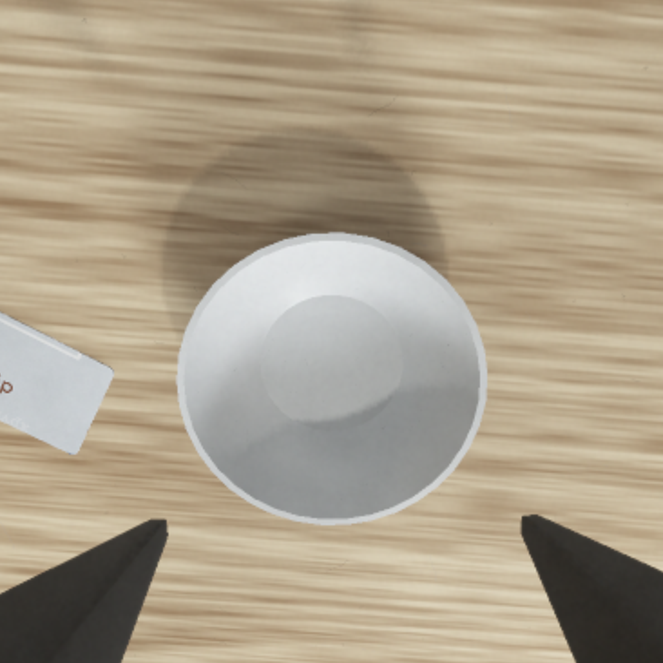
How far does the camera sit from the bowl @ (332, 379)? Maybe 9.8 inches.
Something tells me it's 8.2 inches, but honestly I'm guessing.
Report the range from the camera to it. Its depth is about 9.8 inches.
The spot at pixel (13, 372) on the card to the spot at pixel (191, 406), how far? Somewhere around 4.1 inches.
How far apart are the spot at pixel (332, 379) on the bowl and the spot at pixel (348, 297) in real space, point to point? I'd say 1.6 inches.
